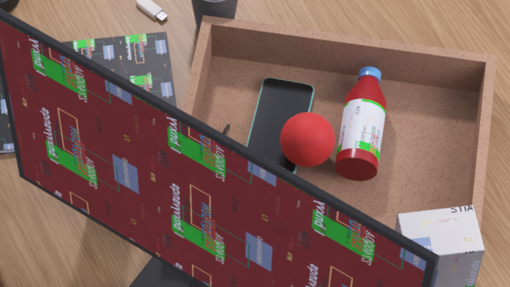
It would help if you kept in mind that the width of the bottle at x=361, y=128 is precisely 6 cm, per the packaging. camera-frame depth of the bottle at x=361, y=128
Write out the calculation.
Physical span ≈ 6.0 cm (as stated)
Opposite edges: (342, 120), (383, 126)
Span in the image = sqrt((383 - 342)^2 + (126 - 120)^2) = 41 px
Focal length ≈ 1630 px
Depth = focal length * physical span / span in the image = 1630 * 6.0 / 41 = 238.5 cm
